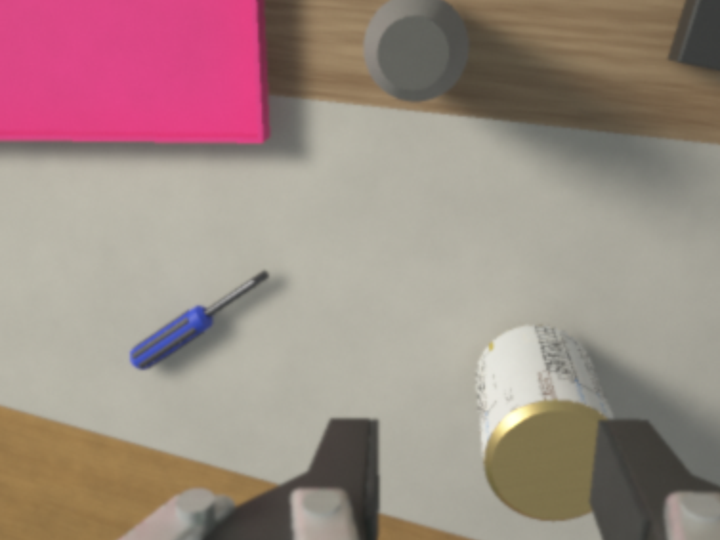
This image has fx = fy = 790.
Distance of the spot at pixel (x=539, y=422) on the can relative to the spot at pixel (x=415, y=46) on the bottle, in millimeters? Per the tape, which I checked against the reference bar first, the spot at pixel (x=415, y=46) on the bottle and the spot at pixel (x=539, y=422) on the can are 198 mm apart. I get 198 mm.
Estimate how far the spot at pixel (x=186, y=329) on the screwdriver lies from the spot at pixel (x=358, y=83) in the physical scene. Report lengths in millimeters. 190 mm
